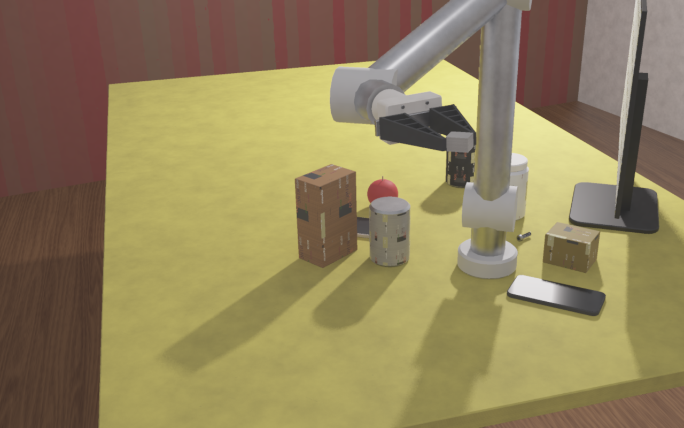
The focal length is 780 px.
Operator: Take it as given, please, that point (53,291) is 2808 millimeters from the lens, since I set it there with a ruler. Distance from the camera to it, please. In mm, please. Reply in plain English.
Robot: Point (53,291) has a depth from the camera of 2808 millimeters.
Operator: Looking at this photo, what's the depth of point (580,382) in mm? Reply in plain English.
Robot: In camera coordinates, point (580,382) has a depth of 952 millimeters.
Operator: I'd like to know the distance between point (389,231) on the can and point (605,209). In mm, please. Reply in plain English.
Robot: In the real scene, point (389,231) on the can and point (605,209) are separated by 442 millimeters, point to point.
